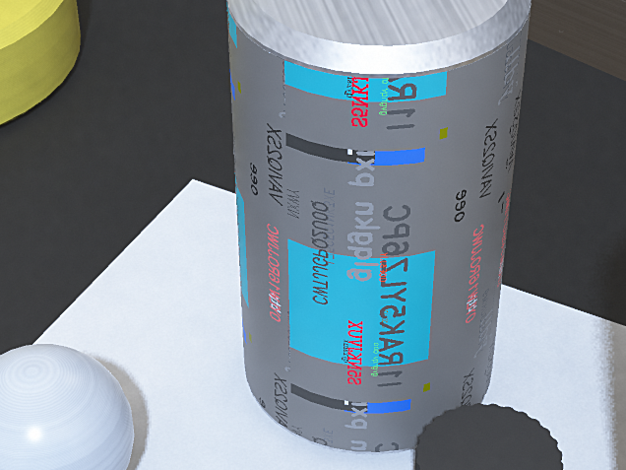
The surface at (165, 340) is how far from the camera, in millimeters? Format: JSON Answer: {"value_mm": 400}
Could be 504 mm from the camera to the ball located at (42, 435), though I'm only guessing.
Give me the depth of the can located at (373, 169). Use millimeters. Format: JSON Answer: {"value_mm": 305}
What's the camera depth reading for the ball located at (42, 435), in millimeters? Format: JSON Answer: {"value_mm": 324}
